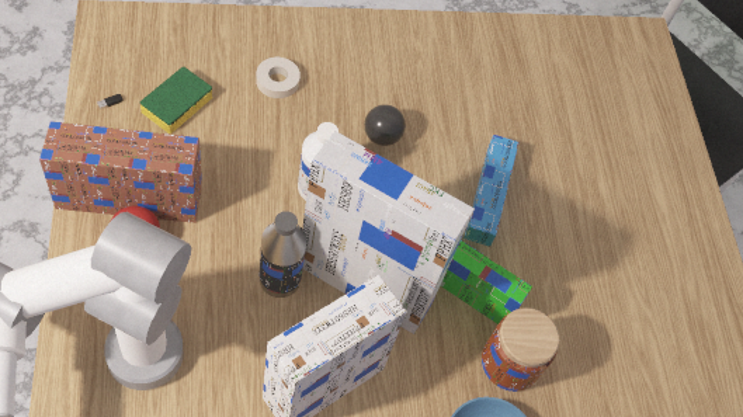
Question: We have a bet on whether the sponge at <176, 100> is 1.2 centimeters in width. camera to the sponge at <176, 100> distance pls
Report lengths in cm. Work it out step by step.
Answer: Physical span ≈ 7.1 cm
Endpoints: (163, 83), (191, 116)
Span in pixels = √((191 − 163)² + (116 − 83)²) = 43 px
Focal length ≈ 920 px
Distance = focal length × physical span / span in pixels = 920 × 7.1 / 43 = 151.9 cm
